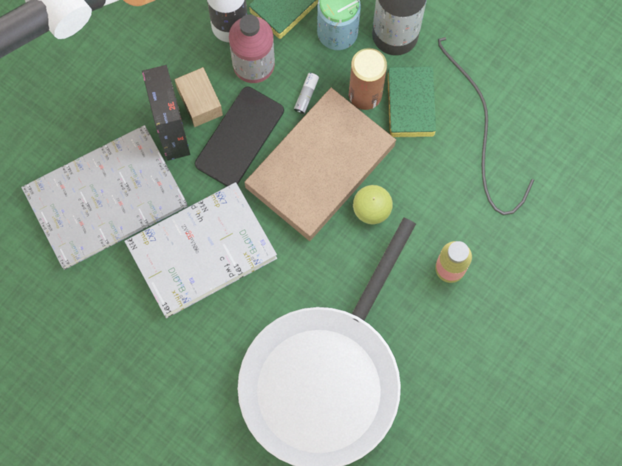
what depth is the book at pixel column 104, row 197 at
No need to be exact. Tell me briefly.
Its depth is about 2 m.
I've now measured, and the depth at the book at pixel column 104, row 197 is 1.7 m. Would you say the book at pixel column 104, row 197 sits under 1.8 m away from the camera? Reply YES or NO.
YES
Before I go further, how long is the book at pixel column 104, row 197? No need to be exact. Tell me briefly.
0.2 m end to end.
